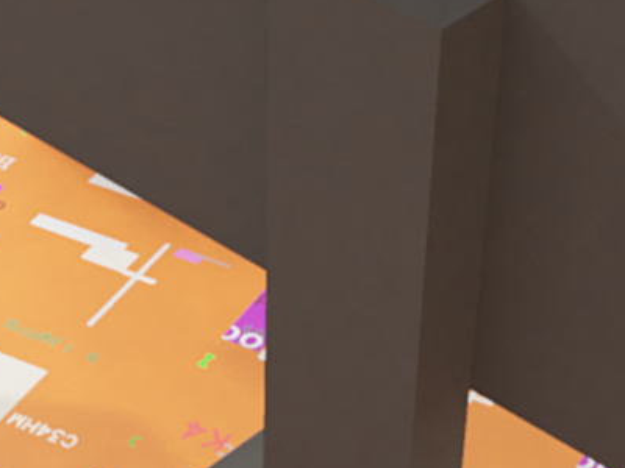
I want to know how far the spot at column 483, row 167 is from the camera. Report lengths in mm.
Approx. 546mm.
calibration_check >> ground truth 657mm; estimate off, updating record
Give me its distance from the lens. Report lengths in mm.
657mm.
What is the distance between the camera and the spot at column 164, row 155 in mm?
Approx. 778mm.
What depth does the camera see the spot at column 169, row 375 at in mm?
Approx. 995mm.
